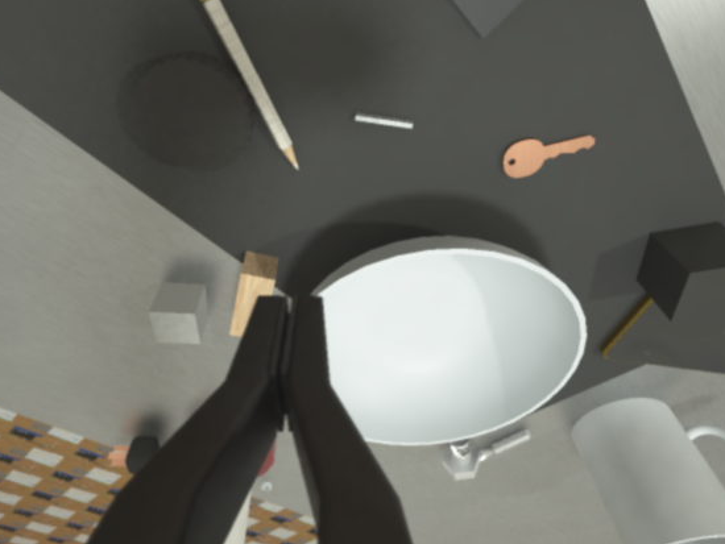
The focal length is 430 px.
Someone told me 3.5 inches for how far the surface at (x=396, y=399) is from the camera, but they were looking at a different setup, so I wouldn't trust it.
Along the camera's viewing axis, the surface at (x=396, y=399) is 13.5 inches out.
